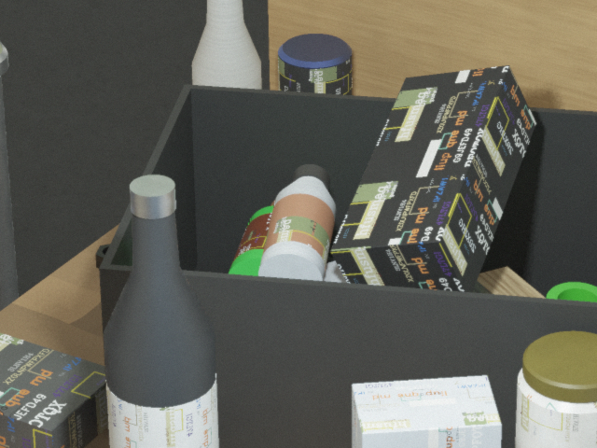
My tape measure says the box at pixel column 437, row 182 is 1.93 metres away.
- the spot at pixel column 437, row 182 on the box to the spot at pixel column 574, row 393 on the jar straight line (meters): 0.23
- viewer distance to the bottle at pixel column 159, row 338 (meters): 1.74
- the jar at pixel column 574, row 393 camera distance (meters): 1.77
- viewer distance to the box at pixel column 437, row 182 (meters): 1.93
